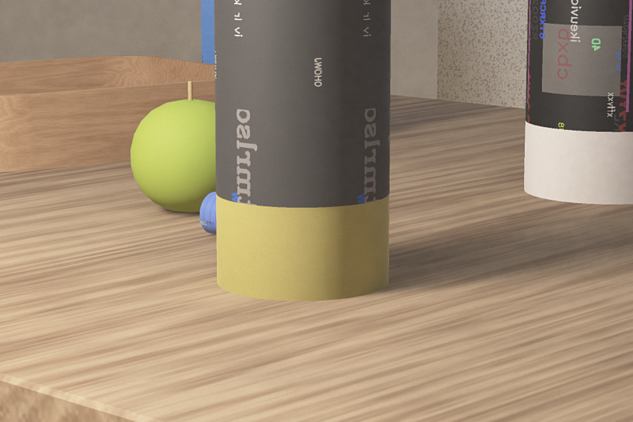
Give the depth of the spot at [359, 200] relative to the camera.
0.759m

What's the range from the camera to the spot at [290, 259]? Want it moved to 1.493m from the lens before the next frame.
0.755m

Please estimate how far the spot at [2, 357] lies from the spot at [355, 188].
0.172m

